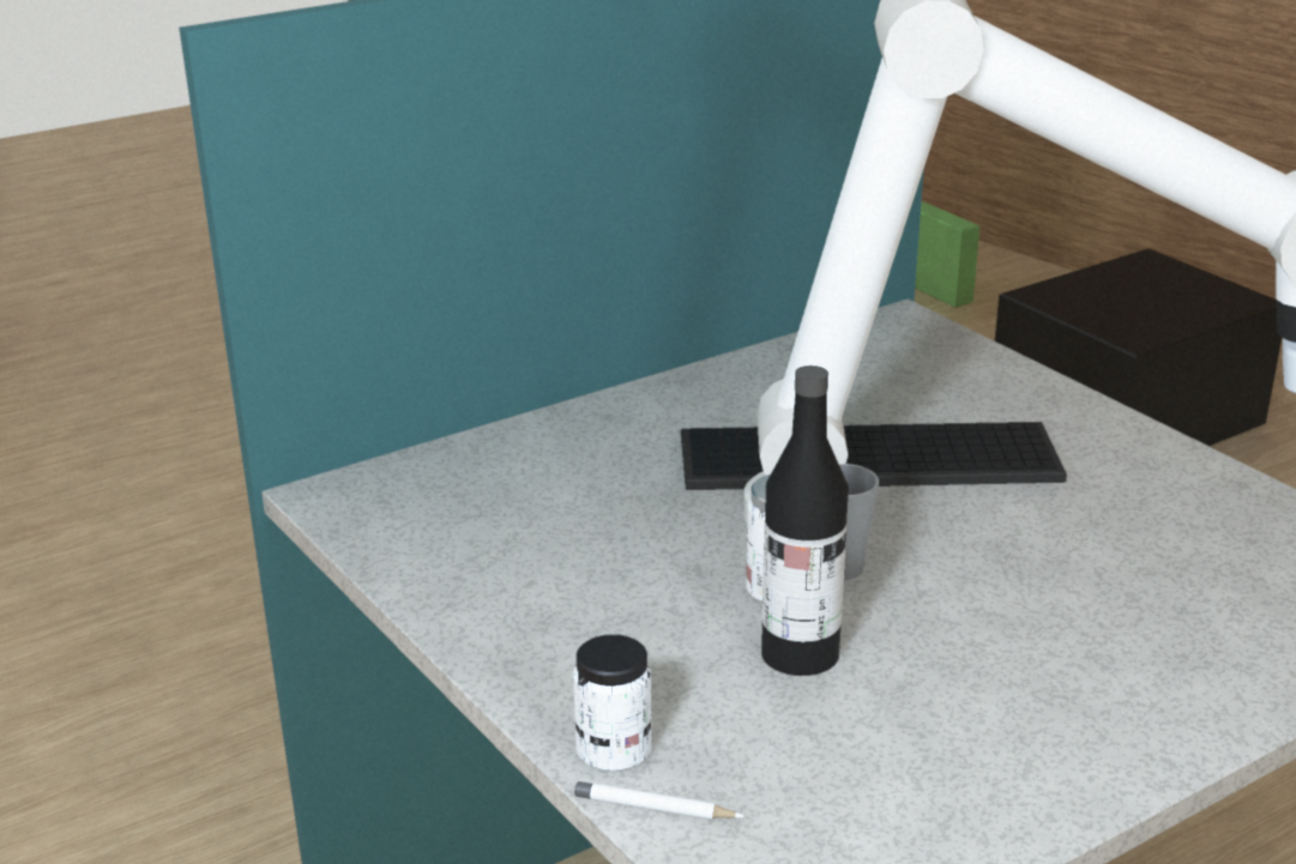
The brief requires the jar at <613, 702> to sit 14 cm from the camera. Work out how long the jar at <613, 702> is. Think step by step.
Distance ≈ 152.7 cm
Endpoints: (611, 634), (613, 769)
Size in pixels = sqrt((613 - 611)^2 + (769 - 634)^2) = 135 px
Focal length ≈ 1750 px
True size = distance * size in pixels / focal length = 152.7 * 135 / 1750 = 11.8 cm
